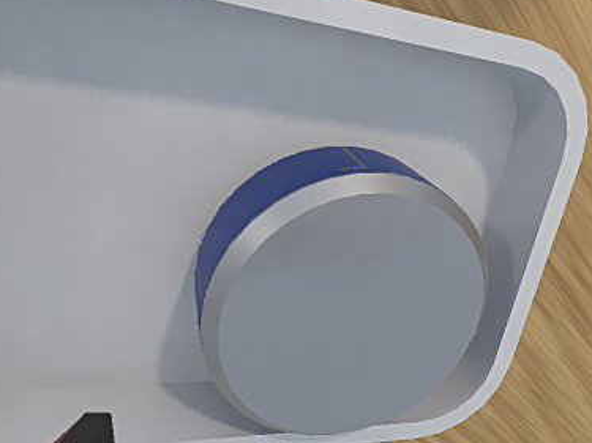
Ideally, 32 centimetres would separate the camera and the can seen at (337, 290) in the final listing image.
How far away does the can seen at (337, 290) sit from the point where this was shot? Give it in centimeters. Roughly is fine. 14 centimetres
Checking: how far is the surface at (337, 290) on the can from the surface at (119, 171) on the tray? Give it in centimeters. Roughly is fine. 7 centimetres
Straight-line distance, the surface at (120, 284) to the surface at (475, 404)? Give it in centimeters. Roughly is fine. 12 centimetres
